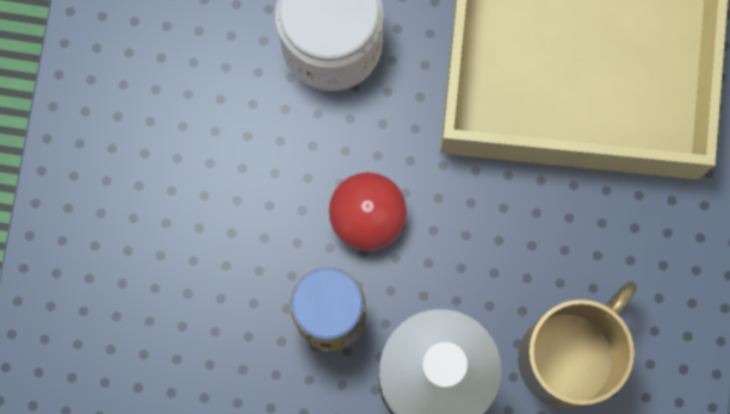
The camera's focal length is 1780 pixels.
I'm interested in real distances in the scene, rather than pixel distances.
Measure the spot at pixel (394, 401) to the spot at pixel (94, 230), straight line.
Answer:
roughly 0.38 m
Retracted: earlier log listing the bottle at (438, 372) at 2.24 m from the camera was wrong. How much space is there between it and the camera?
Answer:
The camera is 1.21 m from the bottle at (438, 372).
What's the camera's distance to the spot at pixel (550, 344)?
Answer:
About 1.52 m from the camera.
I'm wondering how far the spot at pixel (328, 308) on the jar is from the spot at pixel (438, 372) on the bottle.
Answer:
Approximately 0.21 m.
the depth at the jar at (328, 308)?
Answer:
It's about 1.4 m away.
